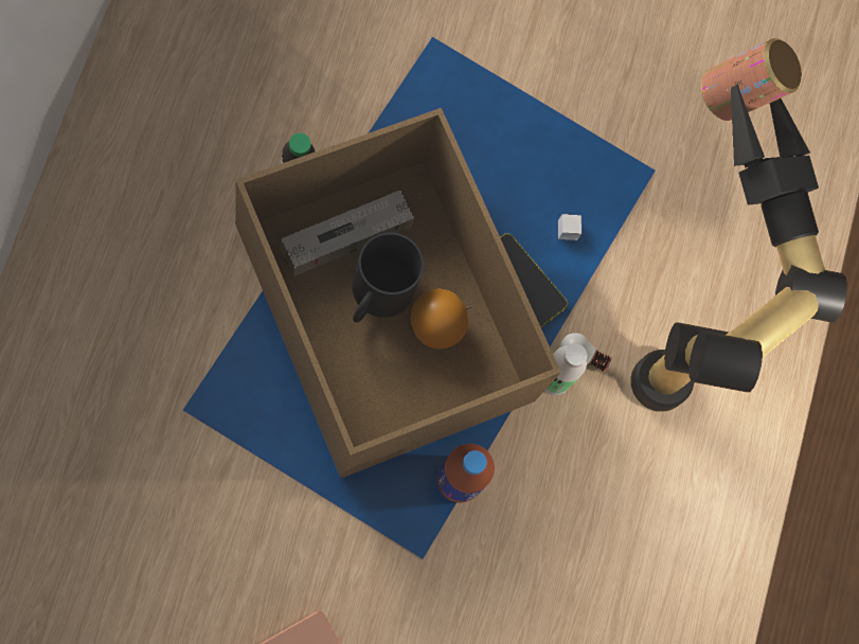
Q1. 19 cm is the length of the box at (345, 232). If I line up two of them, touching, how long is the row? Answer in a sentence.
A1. Going by the figure you gave, it's 38 cm.

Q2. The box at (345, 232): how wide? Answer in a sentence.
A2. The box at (345, 232) has a width of 5 cm.

